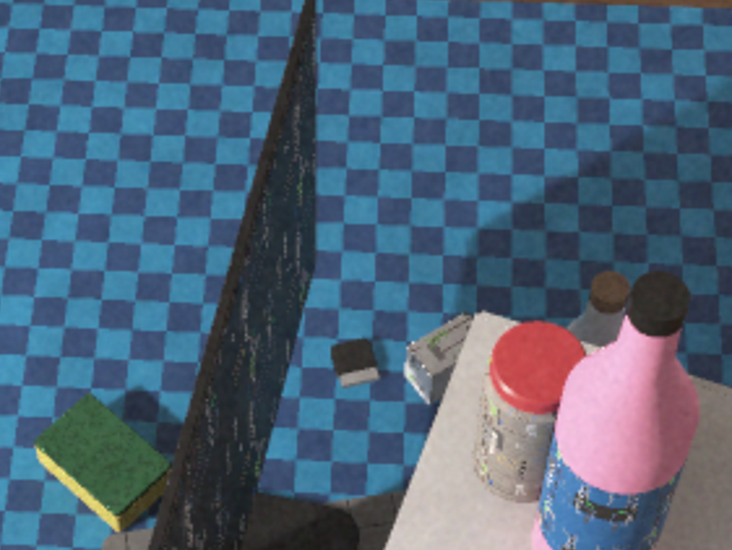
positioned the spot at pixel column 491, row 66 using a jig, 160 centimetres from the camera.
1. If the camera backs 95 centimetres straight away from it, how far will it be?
255 centimetres
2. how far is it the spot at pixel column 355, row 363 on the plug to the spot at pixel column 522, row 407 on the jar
~49.9 centimetres
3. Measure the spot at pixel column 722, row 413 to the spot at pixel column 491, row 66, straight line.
~58.7 centimetres
